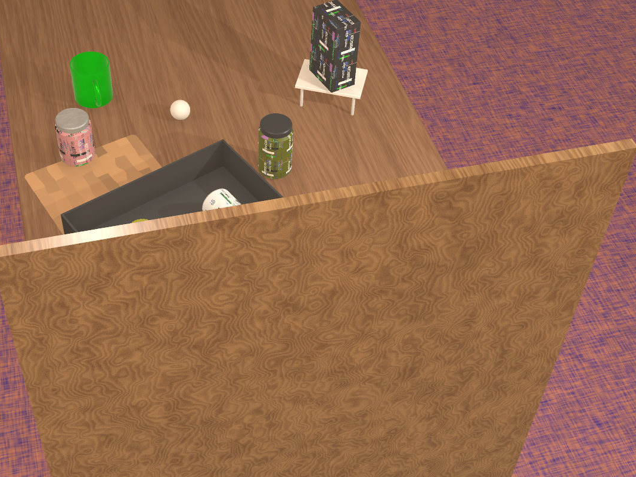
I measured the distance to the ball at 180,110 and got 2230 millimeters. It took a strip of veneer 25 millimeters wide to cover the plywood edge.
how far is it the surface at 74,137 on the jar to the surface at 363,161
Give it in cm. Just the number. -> 61
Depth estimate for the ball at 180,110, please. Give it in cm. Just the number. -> 223
